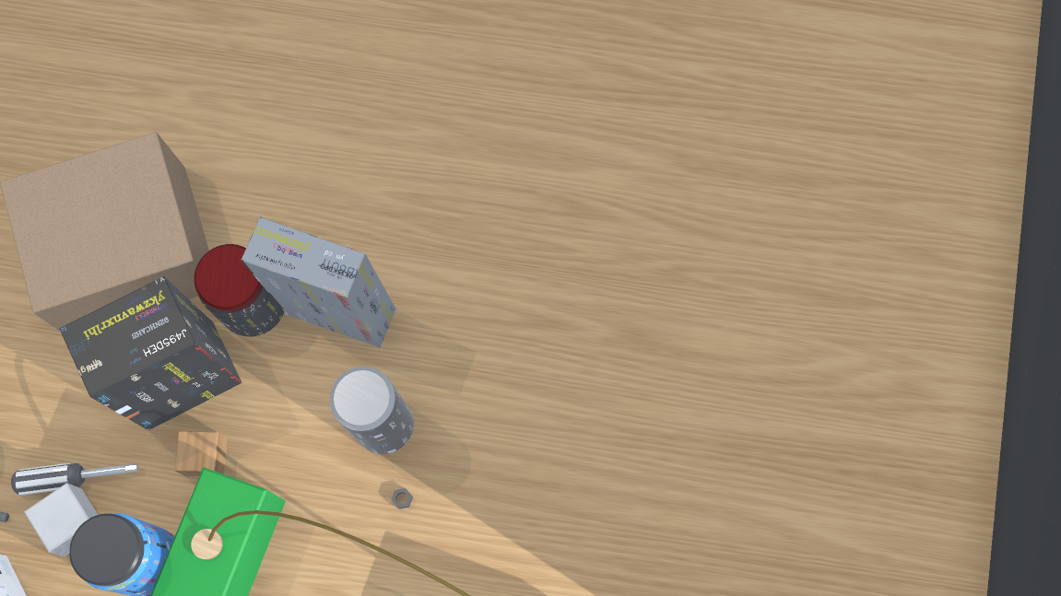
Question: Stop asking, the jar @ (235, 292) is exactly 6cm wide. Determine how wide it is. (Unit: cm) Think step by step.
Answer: Actual span = 6.0 cm, as given
There's nothing to calculate: the width is 6.0 cm.
